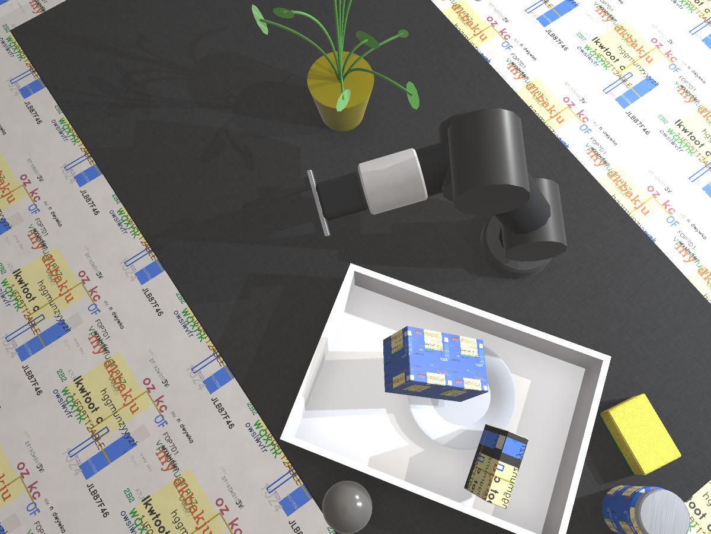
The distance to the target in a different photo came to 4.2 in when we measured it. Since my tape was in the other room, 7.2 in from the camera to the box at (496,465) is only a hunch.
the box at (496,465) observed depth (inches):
31.4
